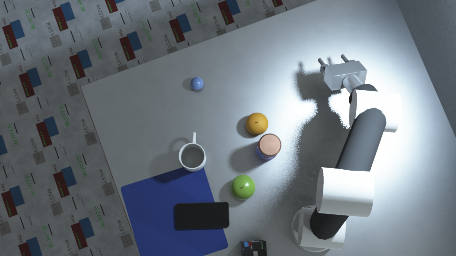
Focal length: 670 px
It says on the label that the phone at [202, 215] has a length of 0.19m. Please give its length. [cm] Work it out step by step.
Physical size ≈ 19.0 cm (your figure)
No estimate is needed, so the answer is 19.0 cm.
